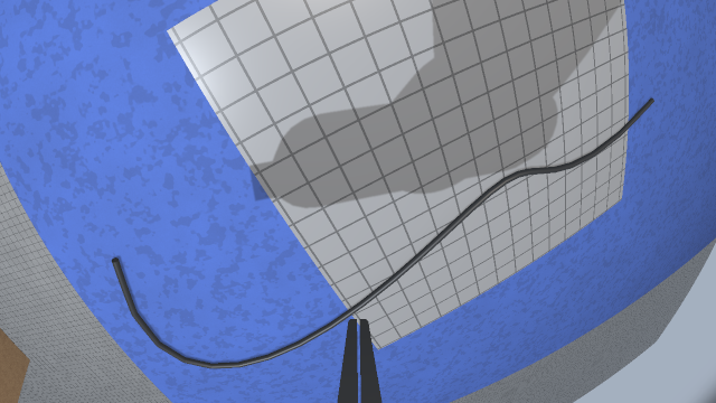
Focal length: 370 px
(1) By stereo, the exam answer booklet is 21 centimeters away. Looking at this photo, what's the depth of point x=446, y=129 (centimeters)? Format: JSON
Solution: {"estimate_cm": 19.1}
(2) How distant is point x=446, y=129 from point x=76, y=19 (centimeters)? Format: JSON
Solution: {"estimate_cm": 18.8}
